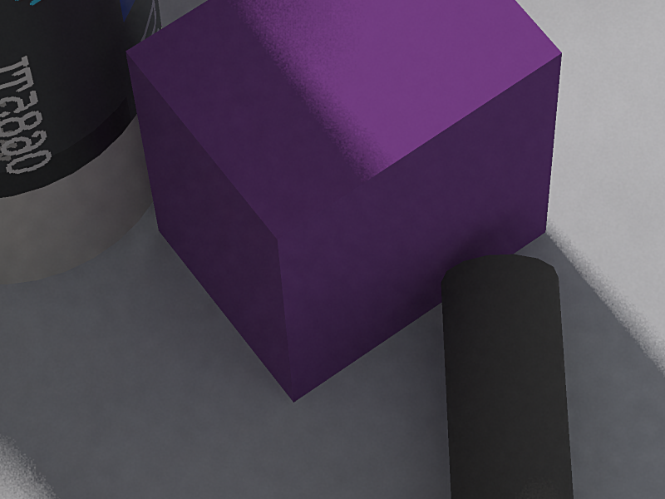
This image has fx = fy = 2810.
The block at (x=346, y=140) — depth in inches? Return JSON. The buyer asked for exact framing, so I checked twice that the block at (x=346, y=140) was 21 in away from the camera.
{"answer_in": 21}
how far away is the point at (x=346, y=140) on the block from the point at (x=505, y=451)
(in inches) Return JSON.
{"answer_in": 2.9}
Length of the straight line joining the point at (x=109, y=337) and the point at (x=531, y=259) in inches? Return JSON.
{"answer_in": 3.7}
